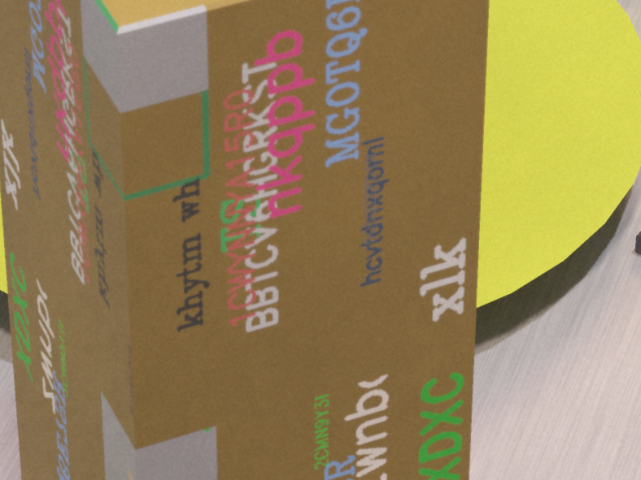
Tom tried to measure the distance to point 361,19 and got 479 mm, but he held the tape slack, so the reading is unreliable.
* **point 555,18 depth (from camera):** 932 mm
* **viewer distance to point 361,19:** 625 mm
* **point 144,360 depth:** 655 mm
